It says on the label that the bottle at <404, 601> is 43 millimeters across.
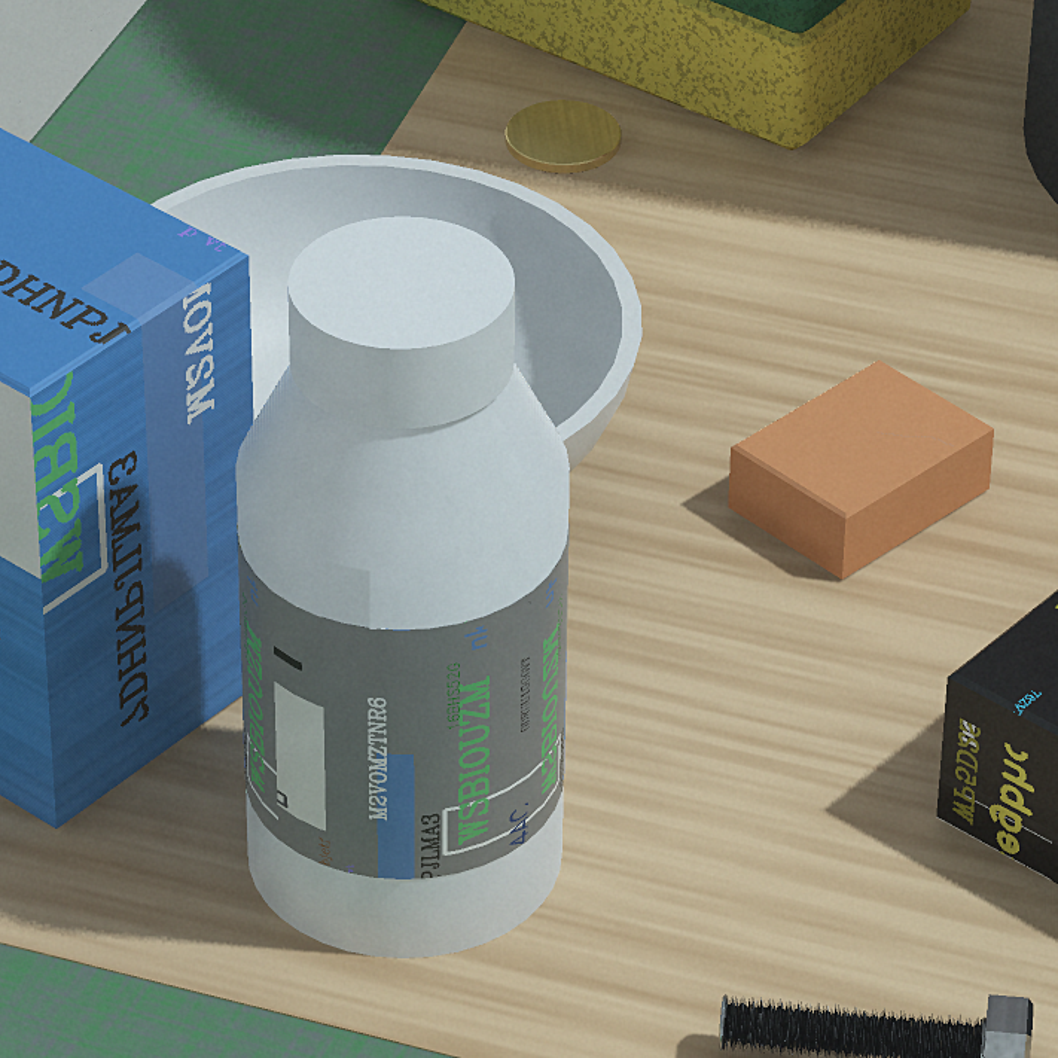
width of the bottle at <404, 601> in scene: 43 millimeters.
